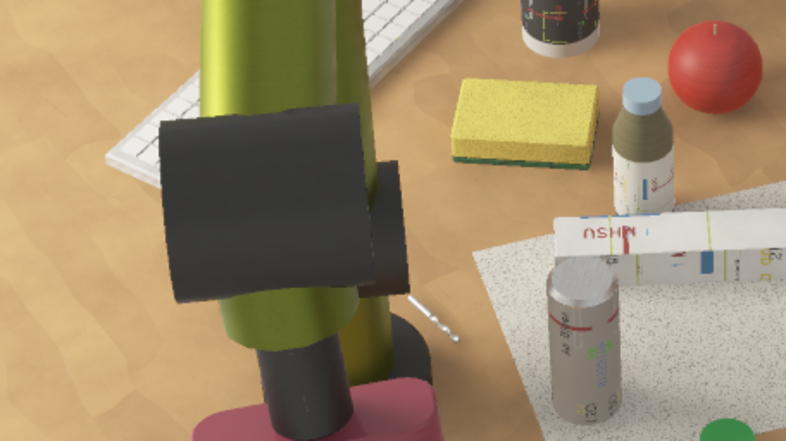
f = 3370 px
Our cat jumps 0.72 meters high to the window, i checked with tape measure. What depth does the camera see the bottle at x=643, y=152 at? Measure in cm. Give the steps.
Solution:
Physical size ≈ 4.6 cm
Opposite edges: (614, 146), (673, 146)
Size in pixels = 673 − 614 = 59 px
Distance = focal length × physical size ÷ size in pixels = 3370 × 4.6 ÷ 59 = 262.7 cm
